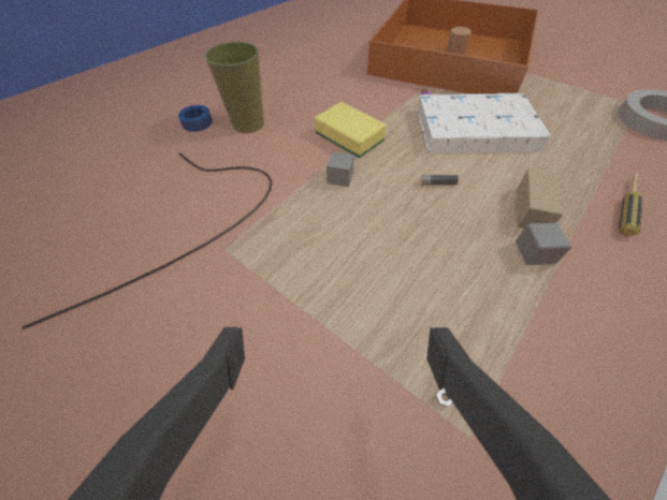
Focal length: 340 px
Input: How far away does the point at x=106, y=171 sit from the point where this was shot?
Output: 50.8 centimetres
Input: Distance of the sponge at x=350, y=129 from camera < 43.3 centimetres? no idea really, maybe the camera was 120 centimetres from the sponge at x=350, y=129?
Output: No
